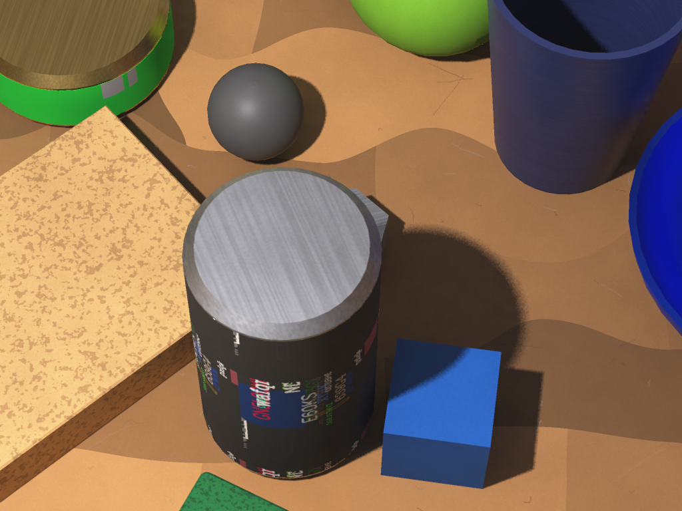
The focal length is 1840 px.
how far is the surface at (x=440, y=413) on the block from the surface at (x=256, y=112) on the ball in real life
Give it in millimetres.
150 mm
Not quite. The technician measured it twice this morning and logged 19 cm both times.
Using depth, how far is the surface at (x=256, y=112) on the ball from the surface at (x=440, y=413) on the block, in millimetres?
190 mm
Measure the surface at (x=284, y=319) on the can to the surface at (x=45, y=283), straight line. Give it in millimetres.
191 mm
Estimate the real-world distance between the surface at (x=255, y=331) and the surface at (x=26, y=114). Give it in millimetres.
278 mm
